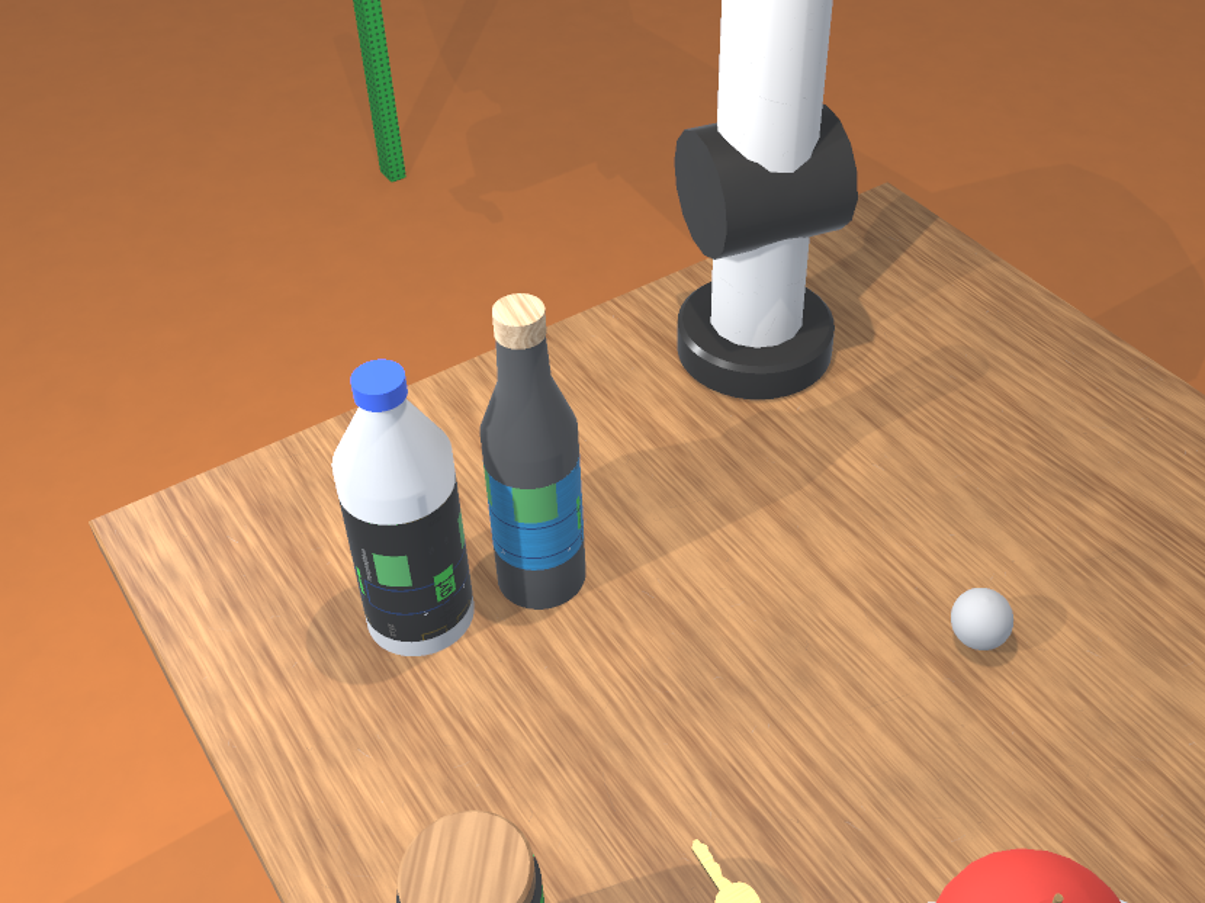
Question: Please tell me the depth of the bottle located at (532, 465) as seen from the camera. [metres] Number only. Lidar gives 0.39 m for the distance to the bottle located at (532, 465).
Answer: 0.39

